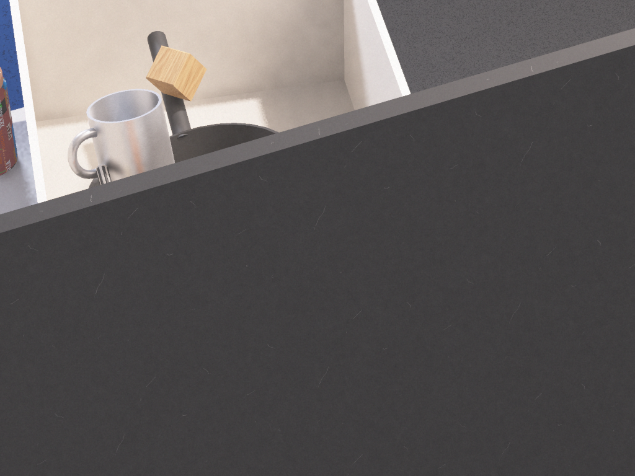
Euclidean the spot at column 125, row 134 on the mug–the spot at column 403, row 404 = 0.5 m.
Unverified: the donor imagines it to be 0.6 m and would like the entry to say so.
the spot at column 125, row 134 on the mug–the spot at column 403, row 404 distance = 0.5 m.
